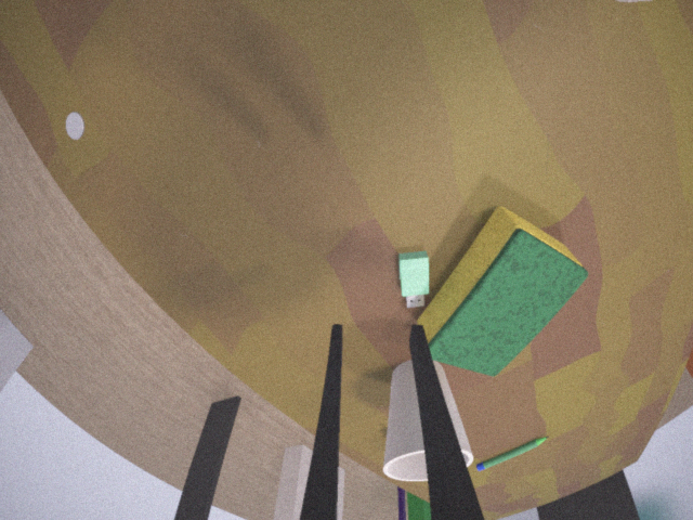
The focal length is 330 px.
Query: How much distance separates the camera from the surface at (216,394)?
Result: 179.9 centimeters.
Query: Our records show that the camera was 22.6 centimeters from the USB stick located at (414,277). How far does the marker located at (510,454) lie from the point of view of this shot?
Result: 39.9 centimeters.
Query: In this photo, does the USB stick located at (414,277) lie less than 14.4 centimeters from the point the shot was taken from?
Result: No.
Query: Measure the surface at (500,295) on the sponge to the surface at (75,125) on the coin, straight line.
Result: 33.3 centimeters.
